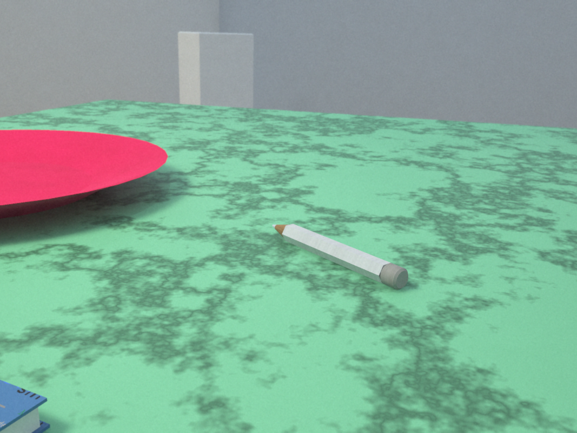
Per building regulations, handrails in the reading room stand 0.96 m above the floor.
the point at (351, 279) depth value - 0.27 m
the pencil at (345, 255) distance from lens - 0.28 m
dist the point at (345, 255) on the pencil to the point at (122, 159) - 0.24 m
